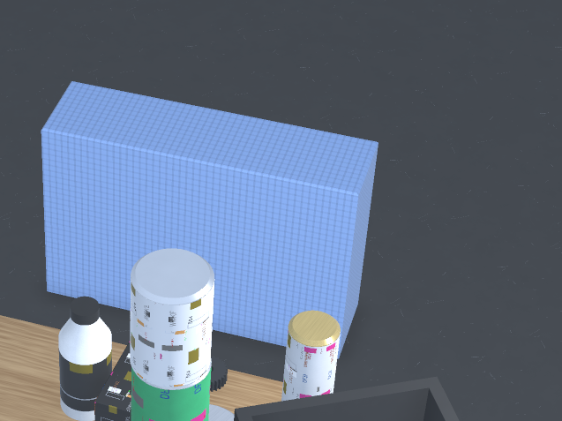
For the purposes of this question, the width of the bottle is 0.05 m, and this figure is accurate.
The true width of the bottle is 0.05 m.
